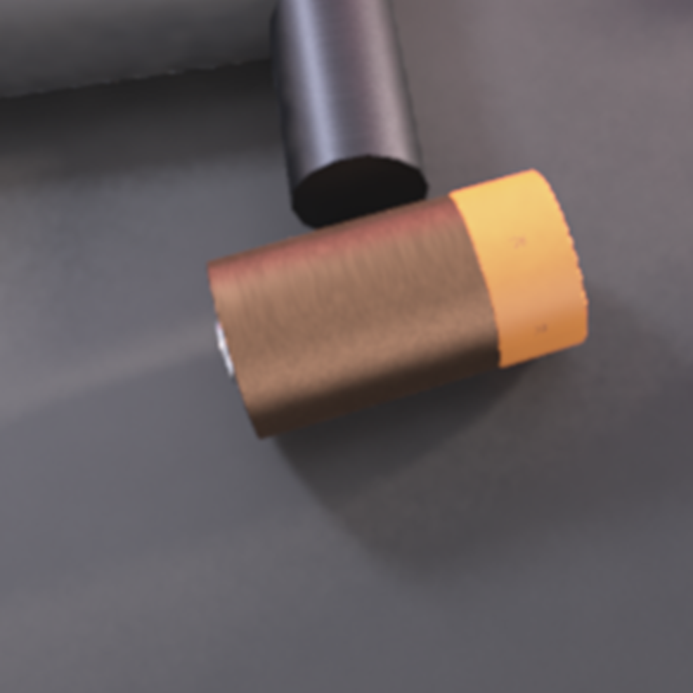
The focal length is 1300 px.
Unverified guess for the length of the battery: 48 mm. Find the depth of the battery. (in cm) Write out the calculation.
Actual size ≈ 6.1 cm
Endpoints: (223, 354), (572, 249)
Size in the image = √((572 - 223)² + (354 - 249)²) = 364 px
Distance from the camera = focal length · actual size / size in the image = 1300 · 6.1 / 364 = 21.8 cm
